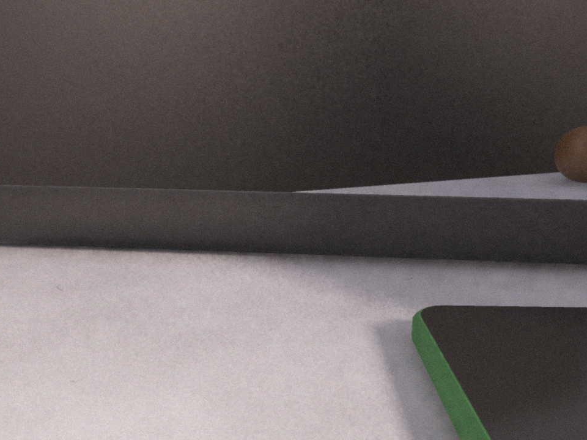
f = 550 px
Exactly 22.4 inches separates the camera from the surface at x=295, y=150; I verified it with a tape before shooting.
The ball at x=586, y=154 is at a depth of 19 inches.
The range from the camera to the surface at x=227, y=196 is 10.2 inches.
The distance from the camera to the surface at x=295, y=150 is 22.4 inches.
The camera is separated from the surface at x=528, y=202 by 9.9 inches.
